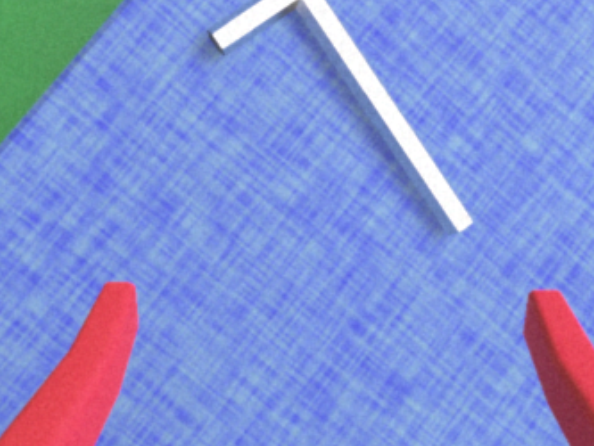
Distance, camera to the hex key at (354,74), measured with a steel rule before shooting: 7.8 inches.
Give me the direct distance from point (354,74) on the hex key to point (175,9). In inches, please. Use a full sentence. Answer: A string stretched from point (354,74) on the hex key to point (175,9) would measure 1.6 inches.
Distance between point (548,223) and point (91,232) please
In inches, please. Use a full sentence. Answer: Taking depth into account, point (548,223) and point (91,232) are 4.1 inches apart.
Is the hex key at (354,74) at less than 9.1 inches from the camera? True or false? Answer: true
